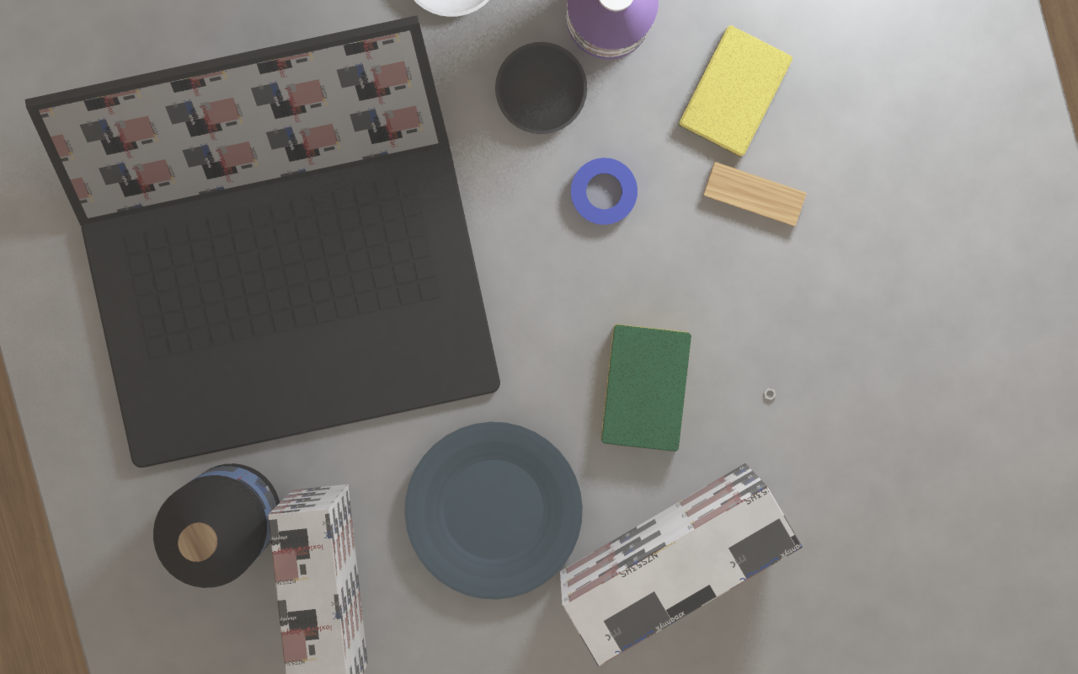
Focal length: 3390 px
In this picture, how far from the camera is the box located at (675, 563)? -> 2.74 meters
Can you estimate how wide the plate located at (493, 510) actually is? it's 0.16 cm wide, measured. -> 0.16 cm can't be right. It looks like about 0.16 meters.
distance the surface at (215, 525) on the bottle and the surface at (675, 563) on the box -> 0.37 meters
